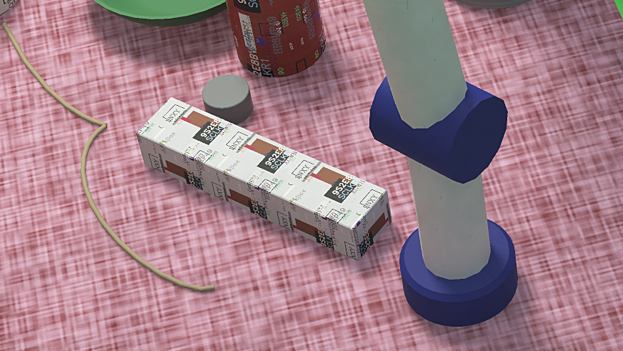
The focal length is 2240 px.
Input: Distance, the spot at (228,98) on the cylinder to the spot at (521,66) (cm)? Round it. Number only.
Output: 23
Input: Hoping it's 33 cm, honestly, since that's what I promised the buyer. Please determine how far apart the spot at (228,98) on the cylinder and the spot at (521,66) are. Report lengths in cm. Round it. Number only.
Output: 23
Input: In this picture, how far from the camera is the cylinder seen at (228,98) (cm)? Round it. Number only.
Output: 175
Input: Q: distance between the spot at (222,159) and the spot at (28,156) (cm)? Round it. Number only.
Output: 18
